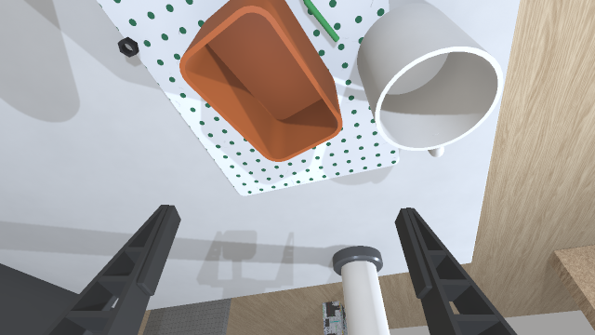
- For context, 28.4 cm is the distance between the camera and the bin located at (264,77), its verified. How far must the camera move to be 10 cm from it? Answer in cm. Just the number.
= 18.4
